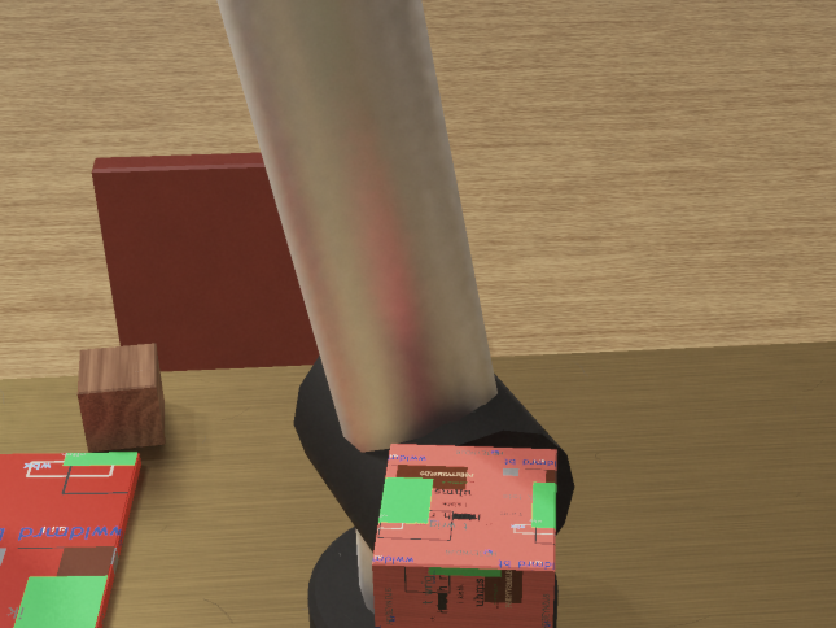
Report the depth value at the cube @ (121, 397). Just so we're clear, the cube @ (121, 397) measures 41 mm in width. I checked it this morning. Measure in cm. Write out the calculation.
True span = 4.1 cm, as given
Endpoints: (79, 401), (162, 393)
Span in pixels = √((162 − 79)² + (401 − 393)²) = 83 px
Focal length ≈ 1530 px
Distance from the camera = focal length × true span / span in pixels = 1530 × 4.1 / 83 = 75.6 cm
